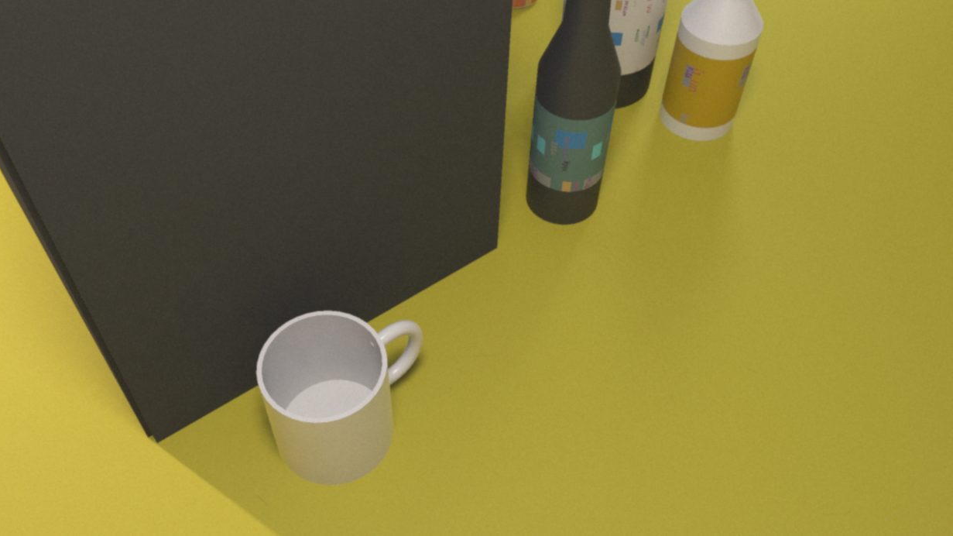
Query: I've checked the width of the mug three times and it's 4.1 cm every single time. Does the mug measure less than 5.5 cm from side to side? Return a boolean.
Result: true
